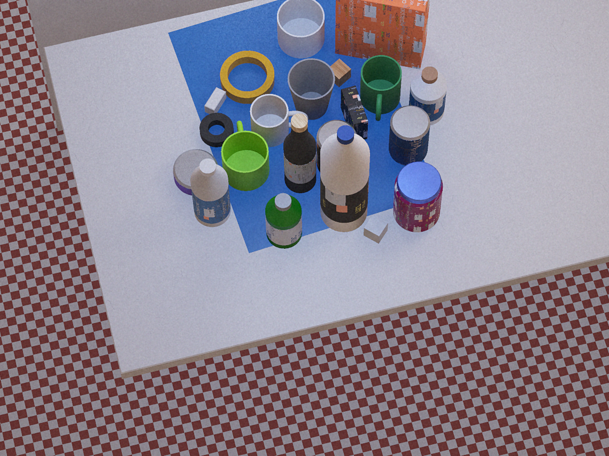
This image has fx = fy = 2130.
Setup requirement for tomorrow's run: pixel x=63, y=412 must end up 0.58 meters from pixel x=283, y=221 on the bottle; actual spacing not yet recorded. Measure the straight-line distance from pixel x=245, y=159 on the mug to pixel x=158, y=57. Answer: 0.28 meters
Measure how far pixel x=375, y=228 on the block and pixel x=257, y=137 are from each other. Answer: 0.28 meters
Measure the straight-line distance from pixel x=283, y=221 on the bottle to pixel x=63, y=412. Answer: 0.91 meters
